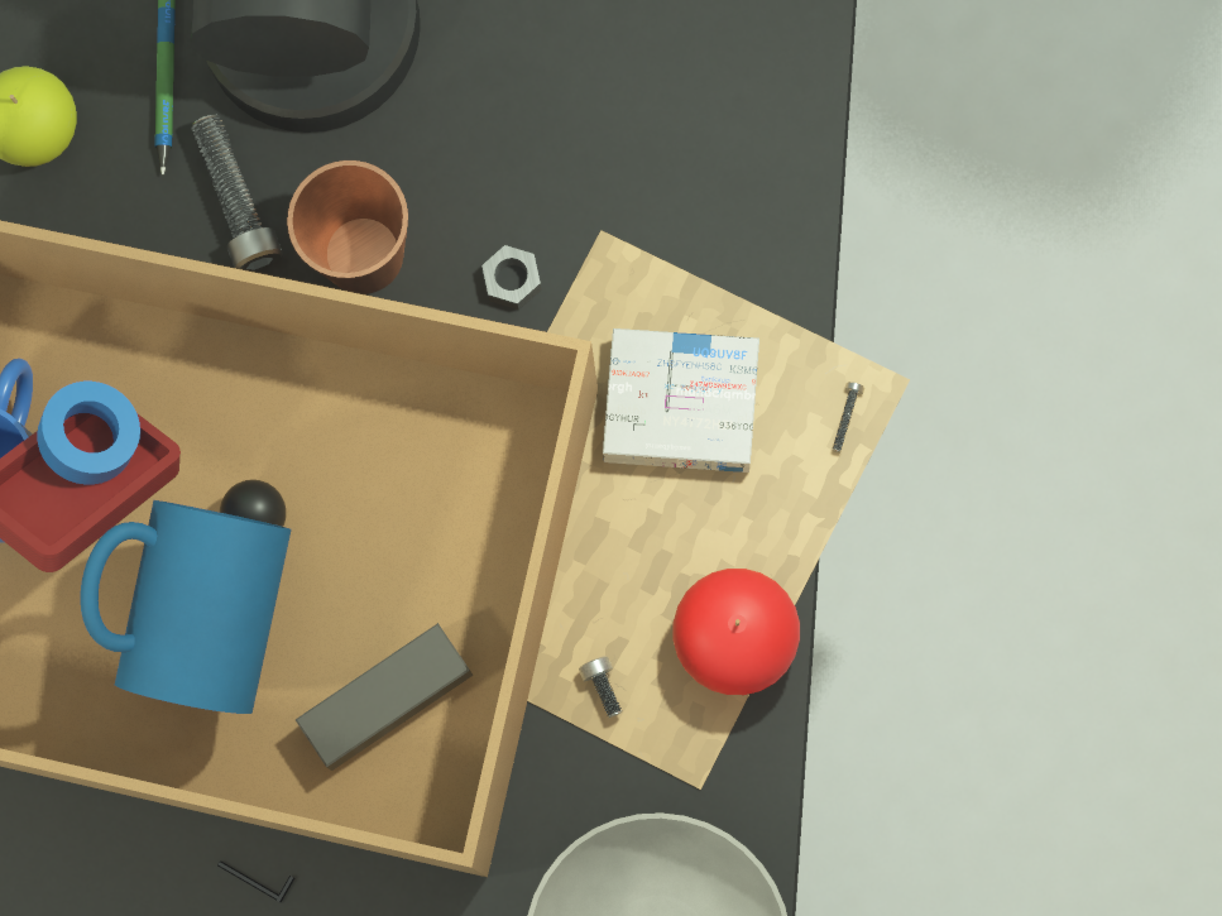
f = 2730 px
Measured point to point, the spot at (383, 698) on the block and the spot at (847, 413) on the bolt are 0.32 meters apart.
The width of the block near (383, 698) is 0.04 meters.
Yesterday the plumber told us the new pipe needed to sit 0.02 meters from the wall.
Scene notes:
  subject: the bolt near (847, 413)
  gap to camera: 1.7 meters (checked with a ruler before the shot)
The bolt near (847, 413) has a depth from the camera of 1.7 meters.
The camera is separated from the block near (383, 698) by 1.67 meters.
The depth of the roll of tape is 1.65 meters.
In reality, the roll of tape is 0.06 meters wide.
